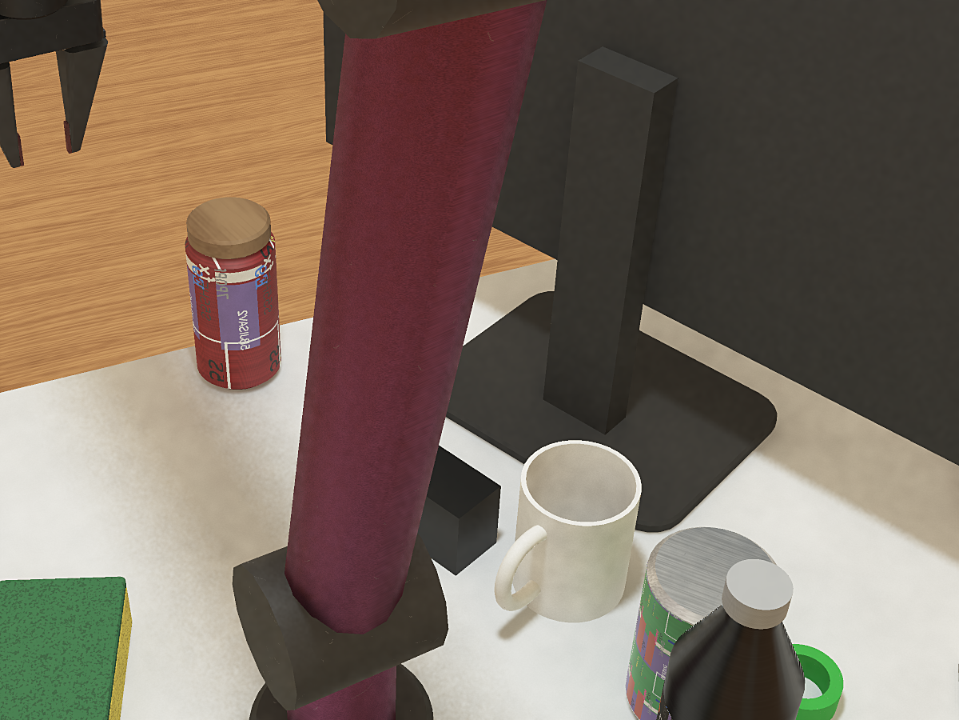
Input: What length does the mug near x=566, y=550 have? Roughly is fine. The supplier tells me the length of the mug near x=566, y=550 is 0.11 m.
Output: 0.11 m.
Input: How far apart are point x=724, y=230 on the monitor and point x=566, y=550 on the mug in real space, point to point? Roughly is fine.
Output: 0.22 m.
